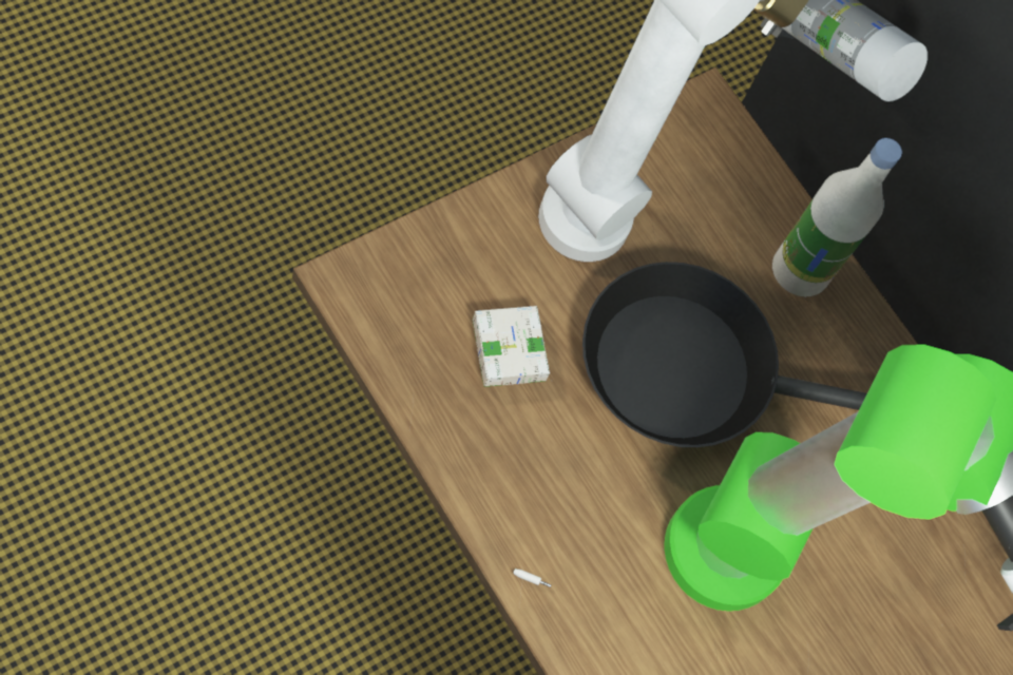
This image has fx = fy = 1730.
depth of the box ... 2.04 meters
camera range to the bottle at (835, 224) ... 2 meters
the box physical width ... 0.08 meters
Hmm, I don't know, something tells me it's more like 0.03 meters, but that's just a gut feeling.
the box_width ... 0.08 meters
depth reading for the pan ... 2.1 meters
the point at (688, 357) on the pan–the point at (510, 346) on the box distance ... 0.22 meters
